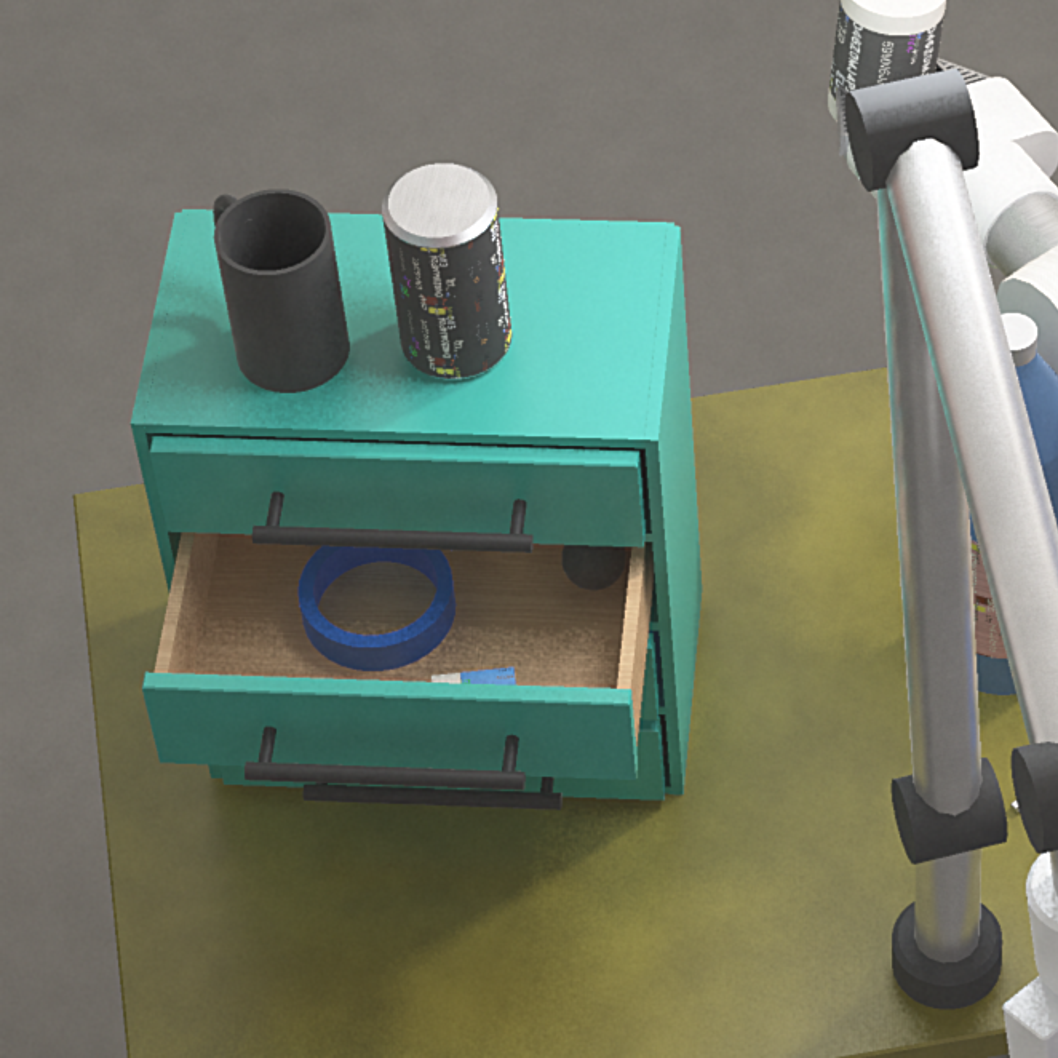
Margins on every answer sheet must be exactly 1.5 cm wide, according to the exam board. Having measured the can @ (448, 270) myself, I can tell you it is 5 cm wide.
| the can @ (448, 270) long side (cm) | 10 |
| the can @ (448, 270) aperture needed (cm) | 5 |
